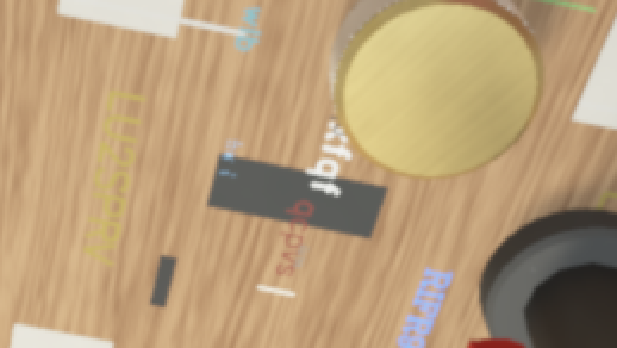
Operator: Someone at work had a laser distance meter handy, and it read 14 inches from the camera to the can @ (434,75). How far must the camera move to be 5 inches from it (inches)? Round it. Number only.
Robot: 9
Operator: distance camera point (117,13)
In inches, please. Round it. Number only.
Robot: 15
